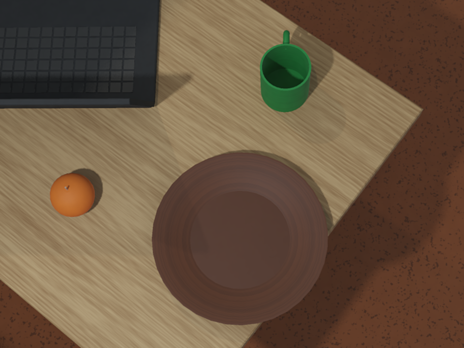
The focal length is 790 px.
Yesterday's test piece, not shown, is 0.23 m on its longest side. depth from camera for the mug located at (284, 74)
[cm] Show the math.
True size ≈ 12.0 cm
Opposite edges: (285, 30), (285, 111)
Size in pixels = 111 − 30 = 81 px
Distance from the camera = focal length × true size ÷ size in pixels = 790 × 12.0 ÷ 81 = 117.0 cm
